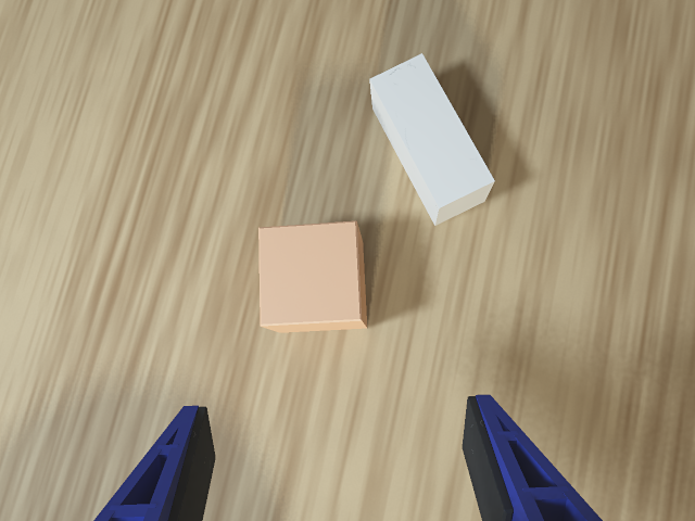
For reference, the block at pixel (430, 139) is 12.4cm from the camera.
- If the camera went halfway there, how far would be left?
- 6.2cm
